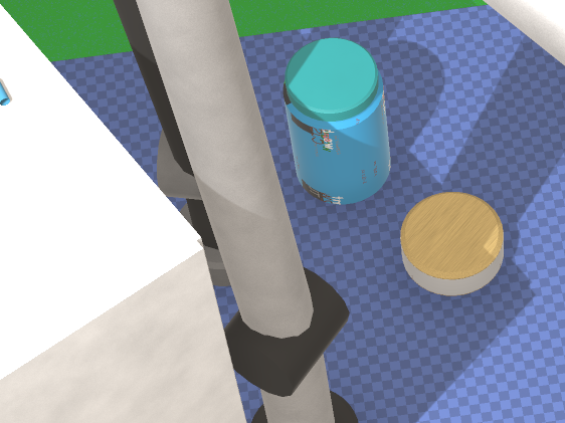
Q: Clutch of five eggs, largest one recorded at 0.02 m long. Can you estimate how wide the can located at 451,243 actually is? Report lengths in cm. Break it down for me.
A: Distance from the camera ≈ 181.0 cm
Opposite edges: (401, 243), (503, 243)
Size in the image = 503 - 401 = 102 px
Focal length ≈ 2210 px
Real size = distance from the camera * size in the image / focal length = 181.0 * 102 / 2210 = 8.4 cm
